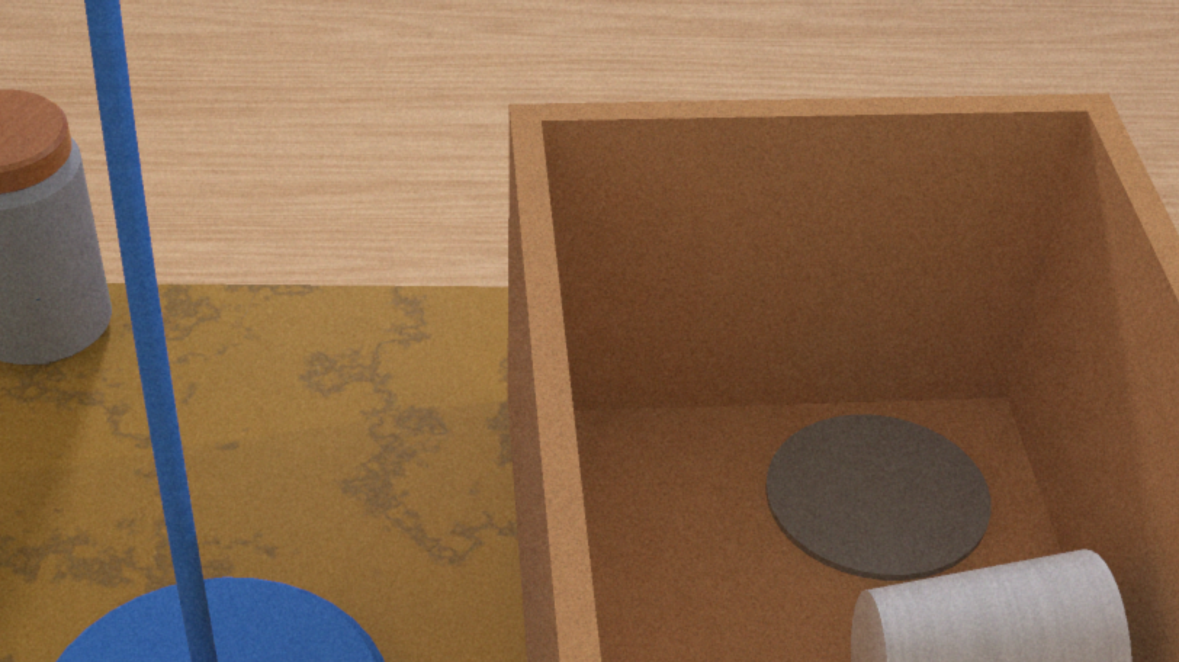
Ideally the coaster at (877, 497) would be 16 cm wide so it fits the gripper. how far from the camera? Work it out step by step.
Actual span ~ 10.4 cm
Opposite edges: (768, 469), (988, 524)
Apparent span = sqrt((988 - 768)**2 + (524 - 469)**2) = 227 px
Focal length ~ 1790 px
Depth = focal length * actual span / apparent span = 1790 * 10.4 / 227 = 82.0 cm
